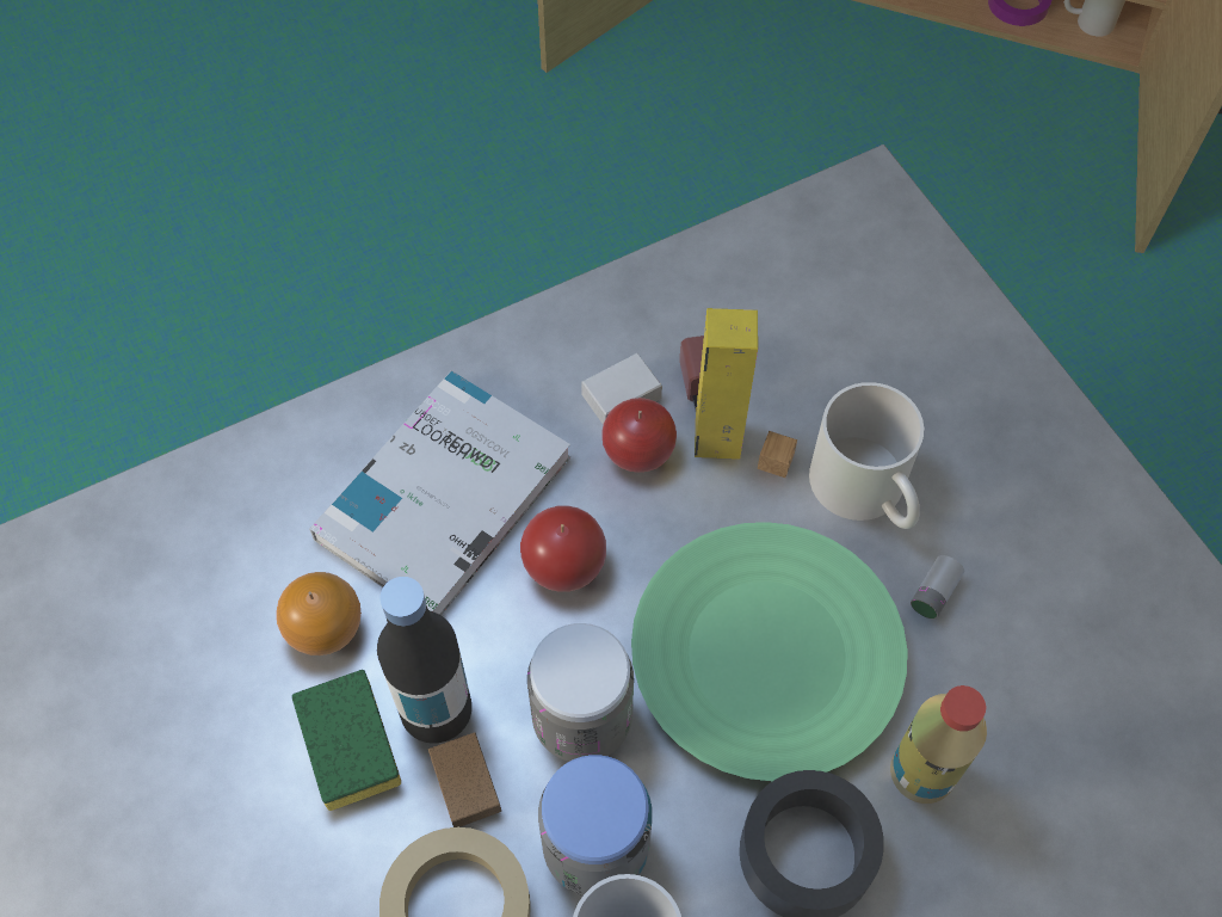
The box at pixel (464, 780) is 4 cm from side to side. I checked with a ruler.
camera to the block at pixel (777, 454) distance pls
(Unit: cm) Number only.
129.5
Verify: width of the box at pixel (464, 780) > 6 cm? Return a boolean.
false
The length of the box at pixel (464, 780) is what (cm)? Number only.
6.6
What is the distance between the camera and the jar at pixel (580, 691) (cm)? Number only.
110.1
